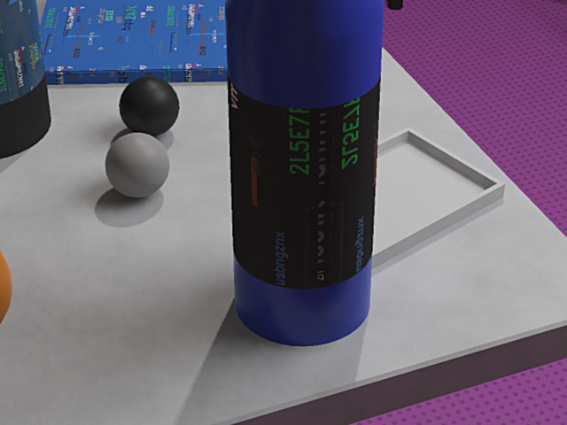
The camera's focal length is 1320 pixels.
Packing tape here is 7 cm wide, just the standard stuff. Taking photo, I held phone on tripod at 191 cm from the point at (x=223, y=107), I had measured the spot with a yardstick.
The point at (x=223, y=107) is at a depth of 191 cm.
